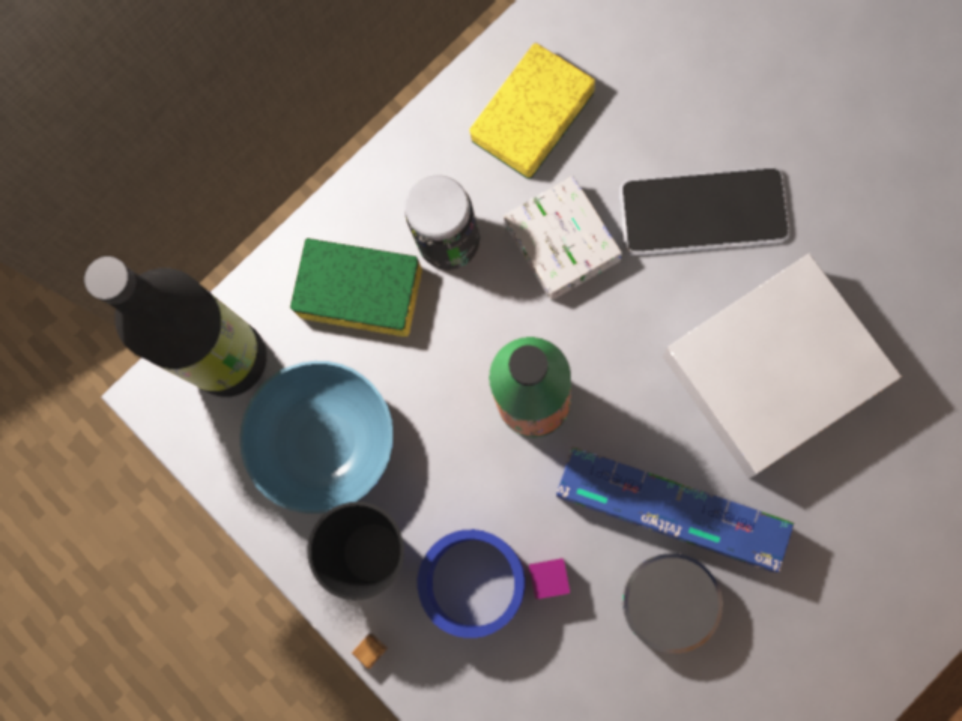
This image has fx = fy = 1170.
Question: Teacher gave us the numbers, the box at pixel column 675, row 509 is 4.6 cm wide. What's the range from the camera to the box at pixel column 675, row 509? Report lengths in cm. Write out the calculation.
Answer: True size = 4.6 cm (from the question)
Endpoints: (666, 535), (683, 486)
Size in pixels = √((683 - 666)² + (535 - 486)²) = 52 px
Distance = focal length · true size / size in pixels = 1170 · 4.6 / 52 = 103.5 cm
